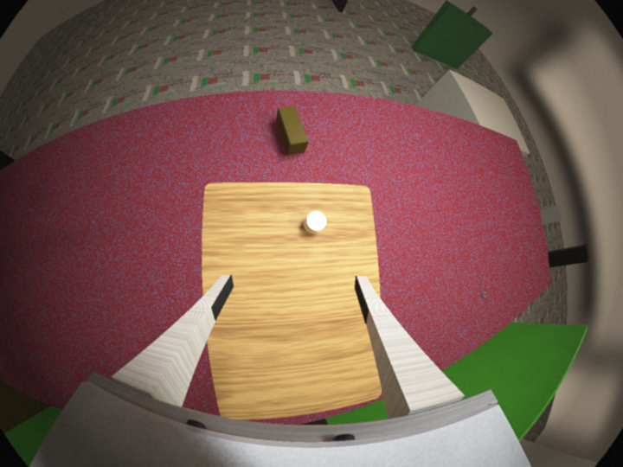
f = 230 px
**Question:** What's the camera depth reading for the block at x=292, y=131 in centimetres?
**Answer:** 33.7 centimetres.

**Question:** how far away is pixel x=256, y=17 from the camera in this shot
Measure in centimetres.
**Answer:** 145.4 centimetres.

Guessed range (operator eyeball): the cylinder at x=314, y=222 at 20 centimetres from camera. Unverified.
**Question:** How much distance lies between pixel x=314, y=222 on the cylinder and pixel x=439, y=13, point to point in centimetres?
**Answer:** 276.6 centimetres.

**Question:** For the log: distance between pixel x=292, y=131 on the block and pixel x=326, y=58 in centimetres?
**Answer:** 171.9 centimetres.

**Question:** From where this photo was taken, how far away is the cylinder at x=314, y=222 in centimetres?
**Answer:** 33 centimetres.

